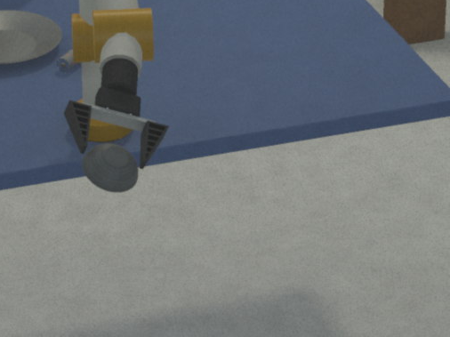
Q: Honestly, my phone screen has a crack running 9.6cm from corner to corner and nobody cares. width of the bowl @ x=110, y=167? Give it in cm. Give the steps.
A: Depth: about 304.1 cm
Edges: (91, 148), (131, 188)
Span in the image = sqrt((131 - 91)^2 + (188 - 148)^2) = 57 px
Focal length: about 2230 px
True span = depth * span in the image / focal length = 304.1 * 57 / 2230 = 7.8 cm
